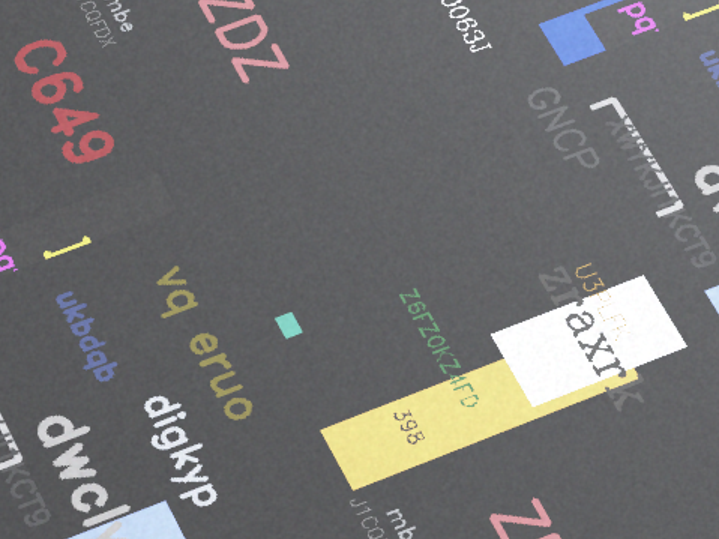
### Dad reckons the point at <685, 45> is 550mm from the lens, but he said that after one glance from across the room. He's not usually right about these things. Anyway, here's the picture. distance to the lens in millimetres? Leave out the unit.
377

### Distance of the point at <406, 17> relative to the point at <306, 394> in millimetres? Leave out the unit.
39

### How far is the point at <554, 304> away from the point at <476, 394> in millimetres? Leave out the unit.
11

